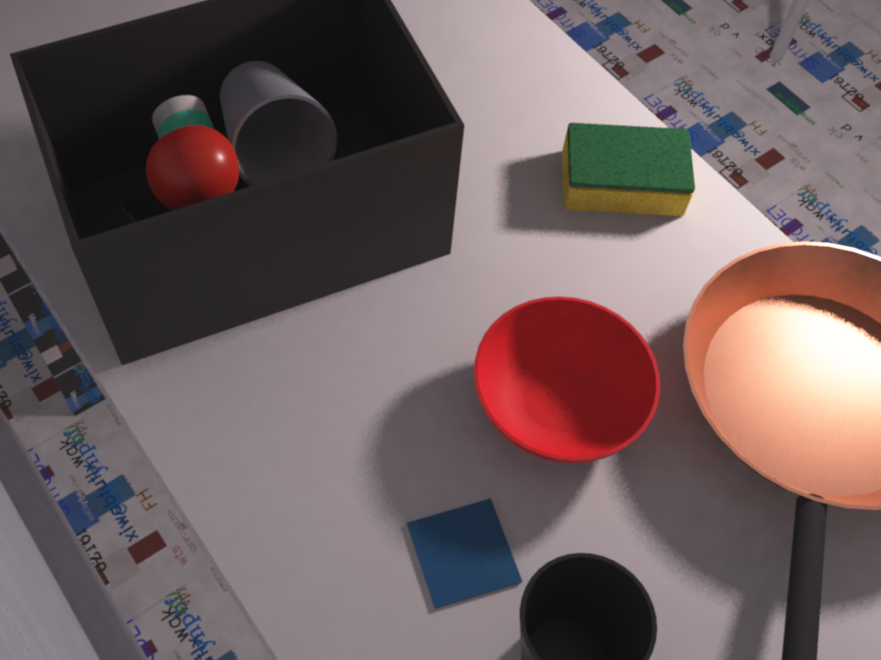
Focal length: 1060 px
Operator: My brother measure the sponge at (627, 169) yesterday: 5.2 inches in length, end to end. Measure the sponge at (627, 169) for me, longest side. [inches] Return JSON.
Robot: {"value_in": 5.2}
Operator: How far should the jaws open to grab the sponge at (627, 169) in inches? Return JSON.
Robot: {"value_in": 3.6}
